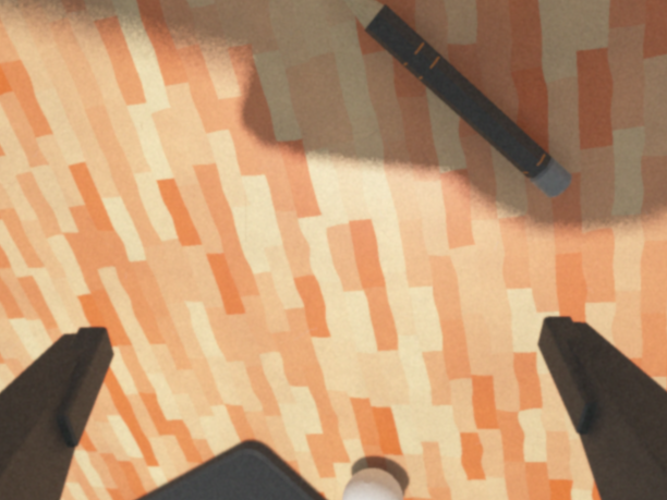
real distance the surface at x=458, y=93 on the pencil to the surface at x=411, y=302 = 88 mm
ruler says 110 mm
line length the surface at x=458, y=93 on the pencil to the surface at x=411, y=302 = 110 mm
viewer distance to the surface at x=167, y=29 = 259 mm
